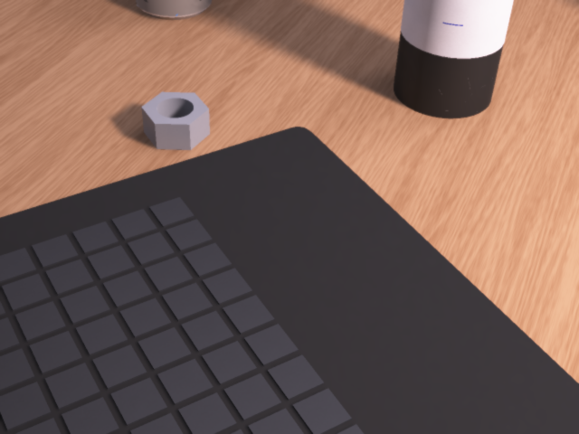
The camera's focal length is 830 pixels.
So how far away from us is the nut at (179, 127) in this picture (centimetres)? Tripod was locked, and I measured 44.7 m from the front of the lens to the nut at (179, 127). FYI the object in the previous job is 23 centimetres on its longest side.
44.7 m can't be right. It looks like about 44.7 centimetres.
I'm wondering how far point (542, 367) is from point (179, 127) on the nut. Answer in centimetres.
Close to 22.4 centimetres.
